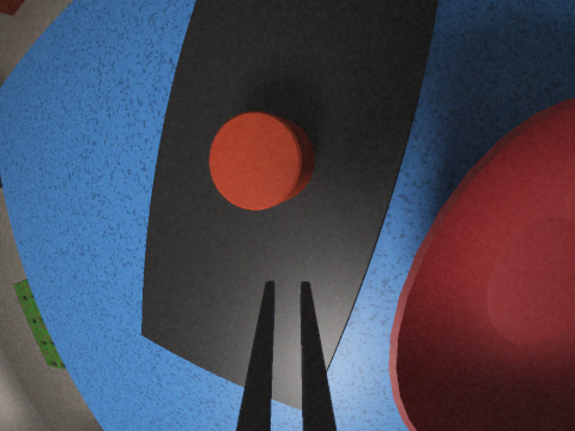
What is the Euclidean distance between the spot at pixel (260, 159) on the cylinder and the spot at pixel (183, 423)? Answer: Around 25.8 centimetres, point to point.
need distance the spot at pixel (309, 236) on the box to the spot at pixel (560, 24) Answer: I get 18.7 centimetres.
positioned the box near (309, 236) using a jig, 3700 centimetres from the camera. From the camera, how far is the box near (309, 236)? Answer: Roughly 14.3 centimetres. The 3700 centimetres figure must have the wrong number or unit.
